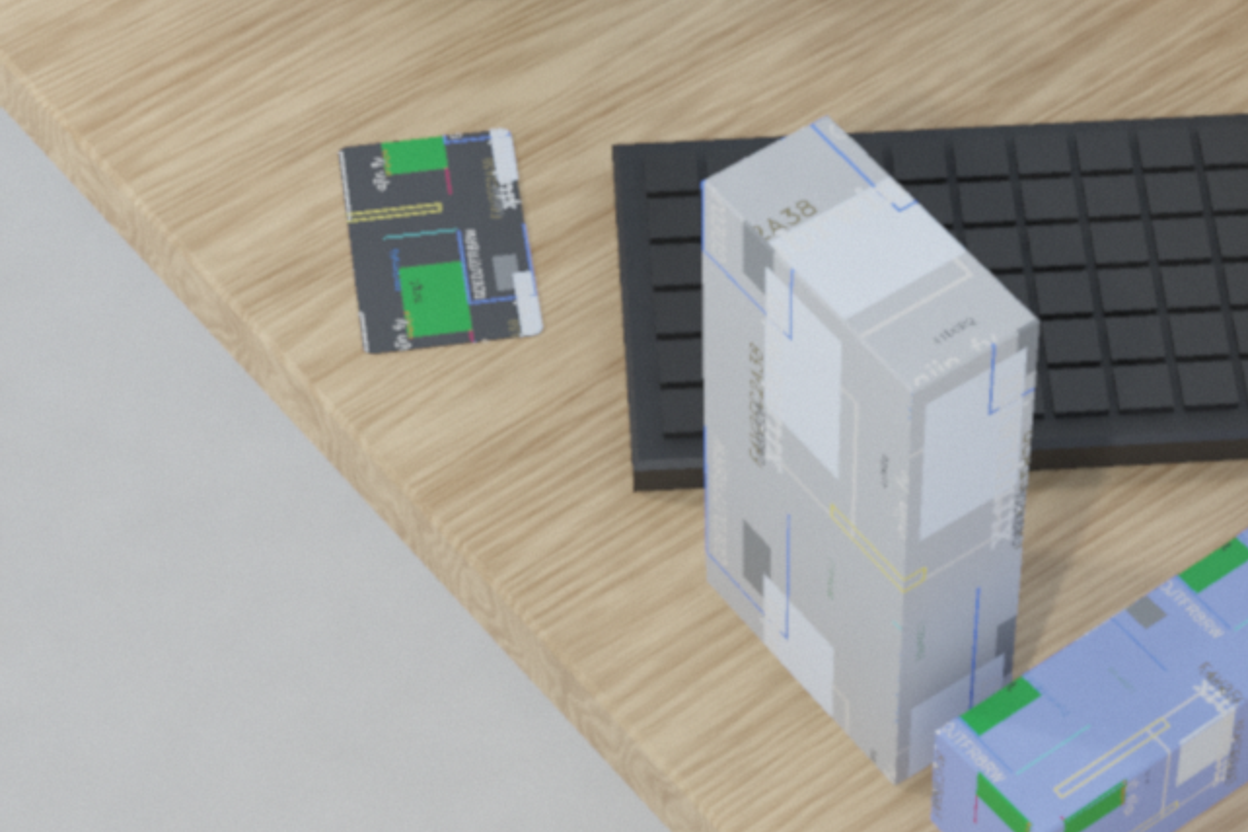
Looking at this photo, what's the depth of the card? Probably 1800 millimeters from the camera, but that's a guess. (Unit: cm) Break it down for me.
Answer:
True size ~ 5.3 cm
Edge pixels: (350, 252), (524, 230)
Apparent size = sqrt((524 - 350)**2 + (252 - 230)**2) = 175 px
Focal length ~ 4390 px
Distance from the camera = focal length * true size / apparent size = 4390 * 5.3 / 175 = 133.0 cm
